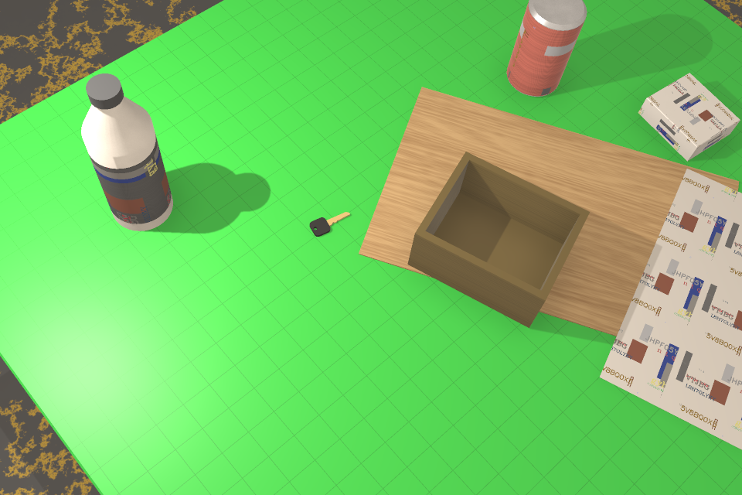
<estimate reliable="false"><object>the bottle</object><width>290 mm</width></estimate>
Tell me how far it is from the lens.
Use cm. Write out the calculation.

Actual span ≈ 6.3 cm
Edges: (93, 163), (156, 139)
Span in pixels = sqrt((156 - 93)^2 + (163 - 139)^2) = 67 px
Focal length ≈ 820 px
Depth = focal length * actual span / span in pixels = 820 * 6.3 / 67 = 77.1 cm
